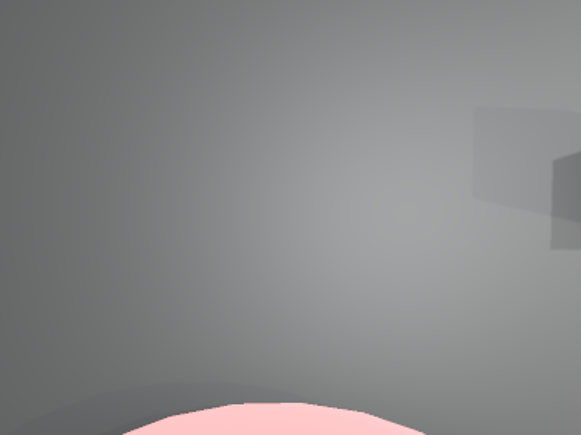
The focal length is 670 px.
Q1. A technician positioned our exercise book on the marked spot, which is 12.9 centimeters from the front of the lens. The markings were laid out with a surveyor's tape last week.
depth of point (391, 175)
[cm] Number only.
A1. 23.5

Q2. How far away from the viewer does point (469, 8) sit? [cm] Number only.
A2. 23.5

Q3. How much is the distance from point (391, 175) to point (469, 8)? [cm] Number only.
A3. 6.5

